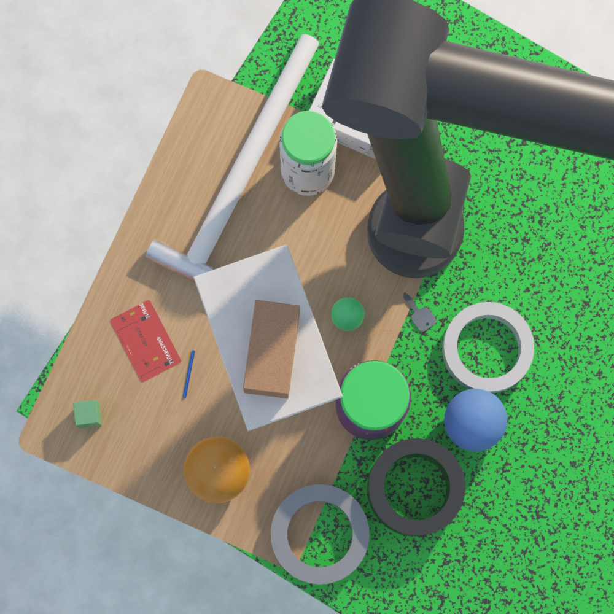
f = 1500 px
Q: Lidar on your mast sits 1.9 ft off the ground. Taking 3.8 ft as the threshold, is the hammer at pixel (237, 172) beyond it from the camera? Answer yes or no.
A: Yes.
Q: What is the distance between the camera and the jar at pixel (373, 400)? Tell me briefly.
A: About 5.5 ft.
